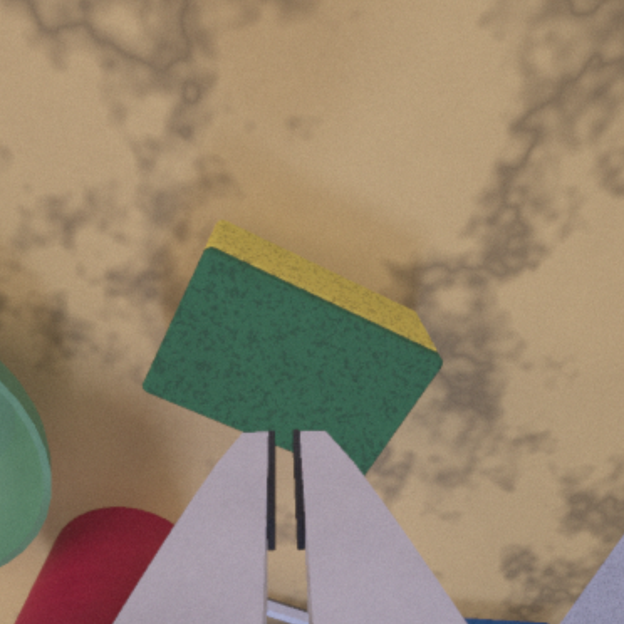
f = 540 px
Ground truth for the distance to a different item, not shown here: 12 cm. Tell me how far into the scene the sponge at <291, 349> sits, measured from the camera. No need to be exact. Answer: About 18 cm
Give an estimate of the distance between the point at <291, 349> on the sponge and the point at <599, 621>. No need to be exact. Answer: About 162 cm
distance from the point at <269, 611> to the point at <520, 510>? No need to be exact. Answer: About 13 cm
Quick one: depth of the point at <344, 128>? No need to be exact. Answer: About 19 cm
